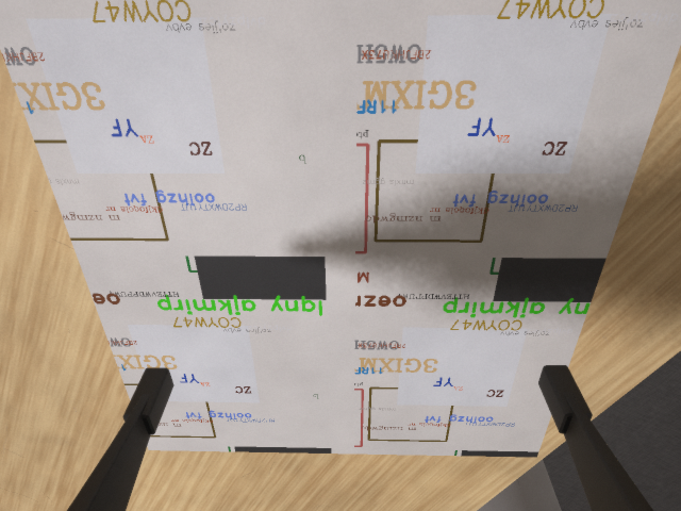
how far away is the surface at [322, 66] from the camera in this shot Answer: roughly 14.9 centimetres
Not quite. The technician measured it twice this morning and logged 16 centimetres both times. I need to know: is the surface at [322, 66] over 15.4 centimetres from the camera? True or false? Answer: true
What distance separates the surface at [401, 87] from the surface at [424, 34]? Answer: roughly 1.8 centimetres
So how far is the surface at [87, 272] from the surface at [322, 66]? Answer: roughly 13.7 centimetres
